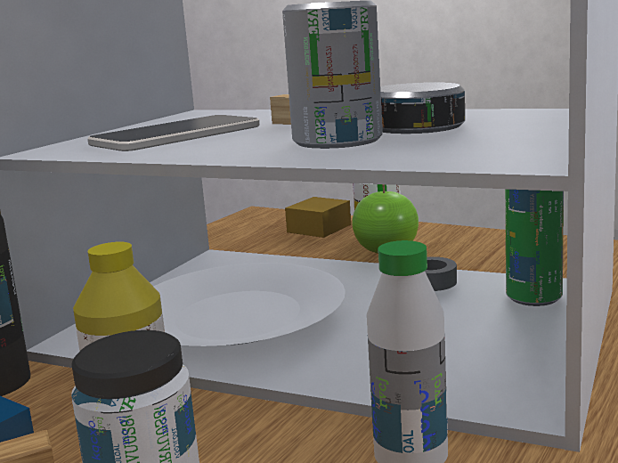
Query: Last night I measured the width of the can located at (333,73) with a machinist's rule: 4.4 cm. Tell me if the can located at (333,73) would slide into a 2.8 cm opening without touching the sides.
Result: No.
